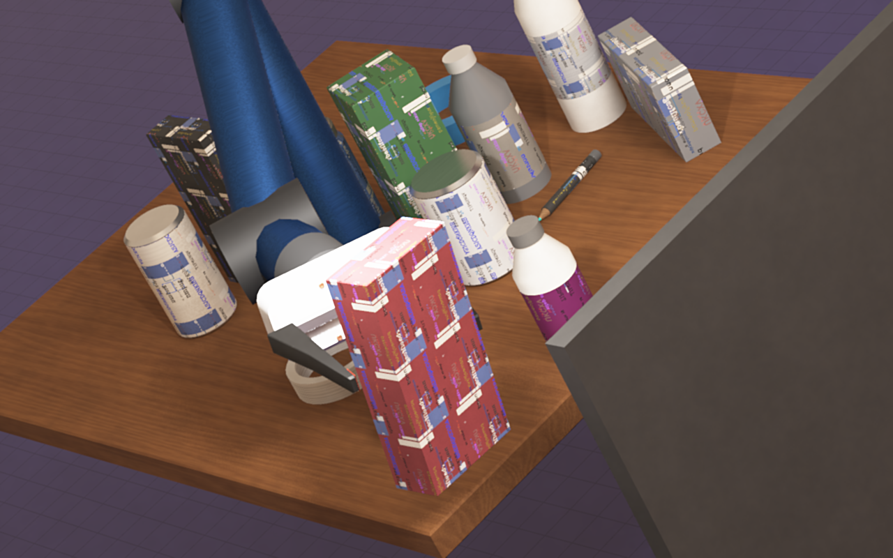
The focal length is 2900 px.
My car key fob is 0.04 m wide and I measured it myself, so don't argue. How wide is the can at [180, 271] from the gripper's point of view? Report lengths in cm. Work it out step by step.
Depth ≈ 282.2 cm
Edge pixels: (151, 288), (209, 254)
Apparent size = √((209 - 151)² + (288 - 254)²) = 67 px
Actual size = depth · apparent size / focal length = 282.2 · 67 / 2900 = 6.5 cm
